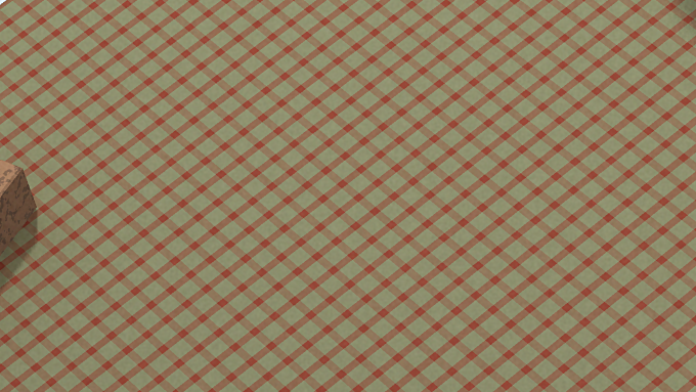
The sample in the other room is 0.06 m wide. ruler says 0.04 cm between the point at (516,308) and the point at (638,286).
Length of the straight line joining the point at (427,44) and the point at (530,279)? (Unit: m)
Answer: 0.12 m
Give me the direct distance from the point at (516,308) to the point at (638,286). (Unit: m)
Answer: Roughly 0.04 m. The 0.04 cm figure must have the wrong number or unit.
